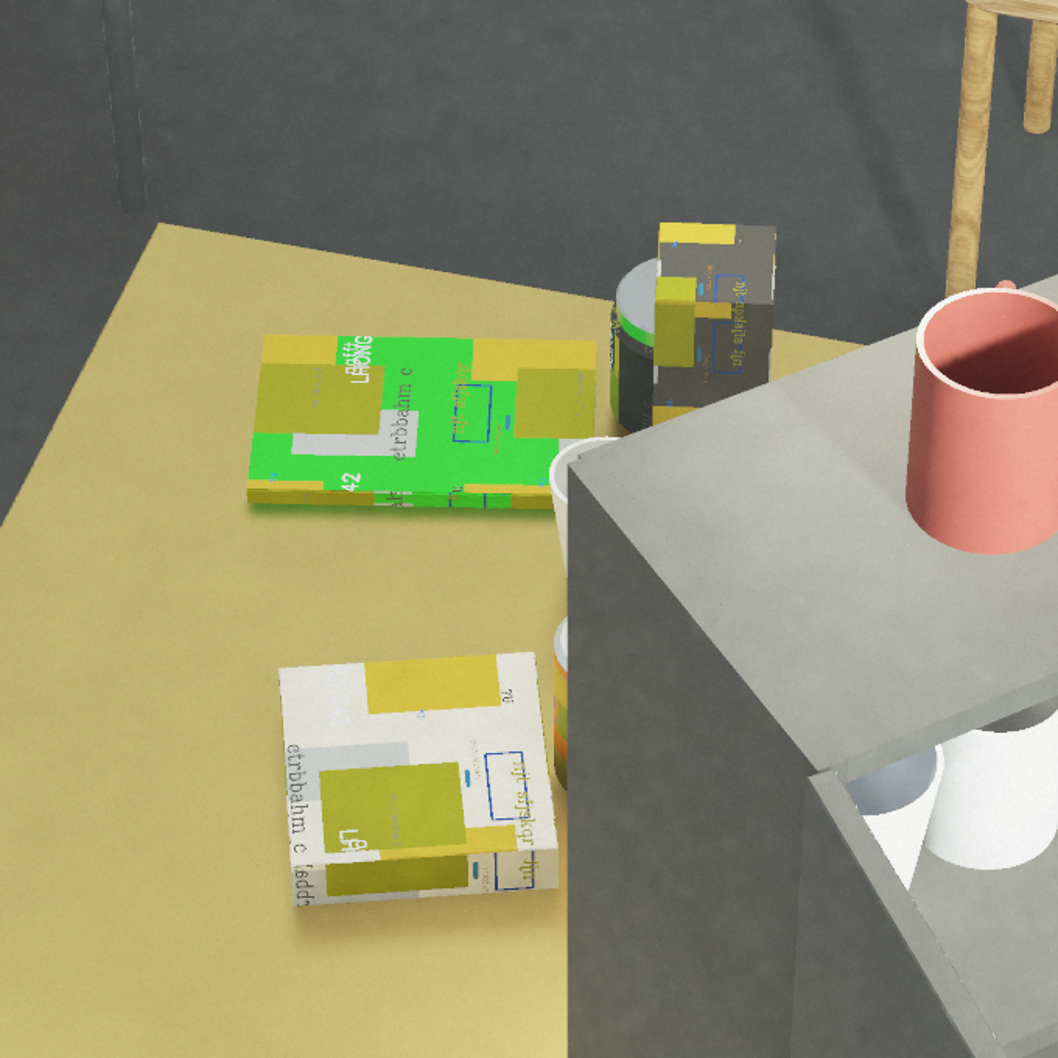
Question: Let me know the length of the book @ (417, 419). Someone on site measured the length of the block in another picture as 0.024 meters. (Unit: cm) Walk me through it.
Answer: Distance from the camera ≈ 288.7 cm
Opposite edges: (255, 418), (593, 425)
Span in the image = √((593 - 255)² + (425 - 418)²) = 338 px
Focal length ≈ 4490 px
Actual span = distance from the camera · span in the image / focal length = 288.7 · 338 / 4490 = 21.7 cm
